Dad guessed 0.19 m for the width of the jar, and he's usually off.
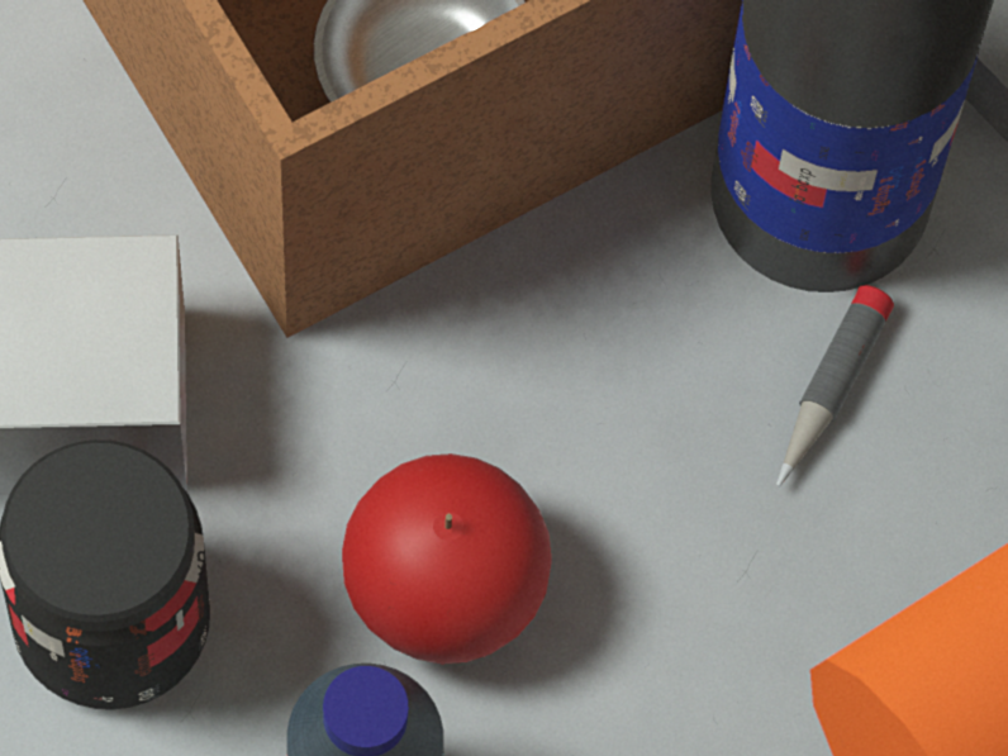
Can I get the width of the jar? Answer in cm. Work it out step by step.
Distance from the camera ≈ 165.7 cm
Opposite edges: (1, 587), (206, 561)
Size in the image = √((206 - 1)² + (587 - 561)²) = 207 px
Focal length ≈ 4540 px
Actual size = distance from the camera · size in the image / focal length = 165.7 · 207 / 4540 = 7.6 cm
